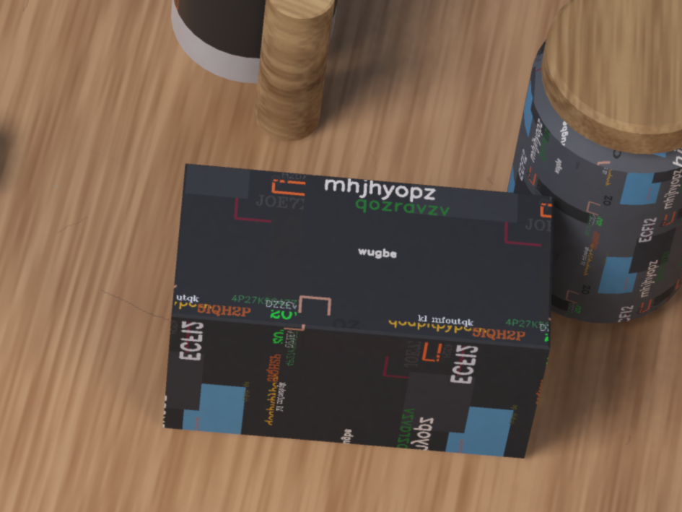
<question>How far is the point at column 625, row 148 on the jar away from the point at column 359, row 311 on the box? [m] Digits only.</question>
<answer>0.1</answer>
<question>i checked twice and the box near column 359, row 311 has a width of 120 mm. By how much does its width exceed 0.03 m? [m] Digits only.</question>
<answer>0.09</answer>
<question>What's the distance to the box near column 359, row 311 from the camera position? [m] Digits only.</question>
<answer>1.2</answer>
